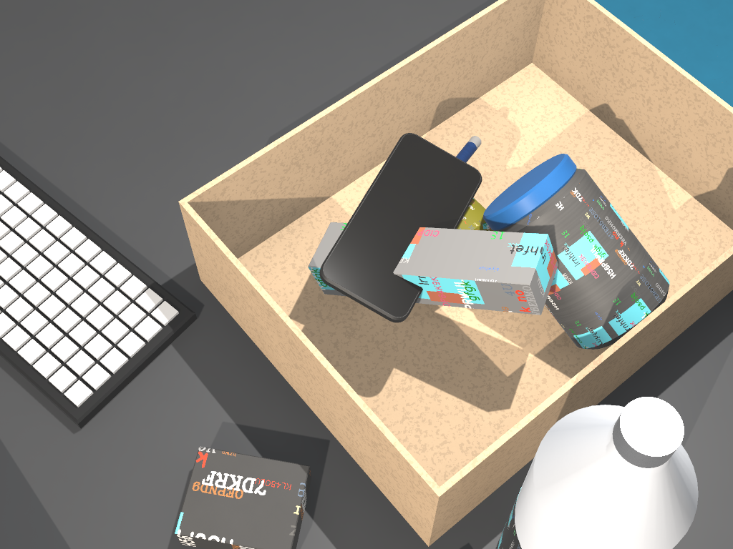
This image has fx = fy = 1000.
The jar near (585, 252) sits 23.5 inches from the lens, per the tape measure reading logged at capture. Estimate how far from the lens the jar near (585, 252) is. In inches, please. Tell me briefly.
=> 23.5 inches, going by the figure you gave.
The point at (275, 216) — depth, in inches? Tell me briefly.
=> Depth: 27.1 inches.
